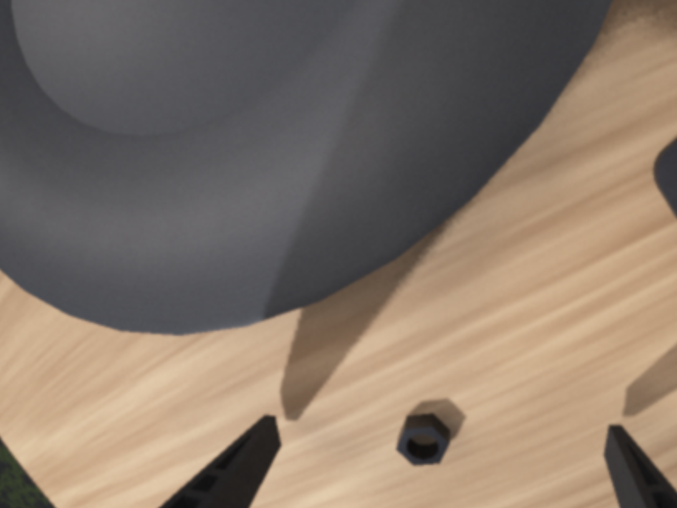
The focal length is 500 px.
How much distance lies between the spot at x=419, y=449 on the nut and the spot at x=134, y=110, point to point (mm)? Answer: 118 mm.
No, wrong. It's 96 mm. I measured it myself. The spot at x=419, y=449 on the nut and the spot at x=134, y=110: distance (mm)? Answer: 96 mm.
